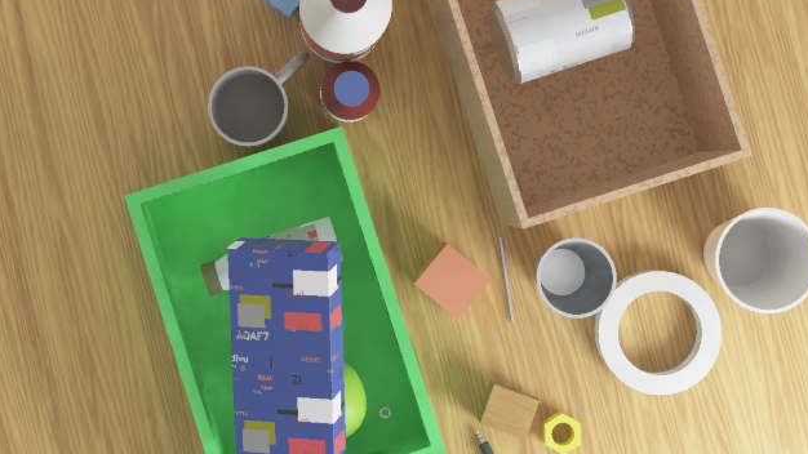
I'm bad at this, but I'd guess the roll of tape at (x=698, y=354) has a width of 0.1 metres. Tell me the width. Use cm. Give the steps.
Distance from the camera: about 172.6 cm
Edges: (610, 300), (711, 366)
Size in the image = sqrt((711 - 610)^2 + (366 - 300)^2) = 121 px
Focal length: about 1920 px
Physical size = distance from the camera * size in the image / focal length = 172.6 * 121 / 1920 = 10.9 cm
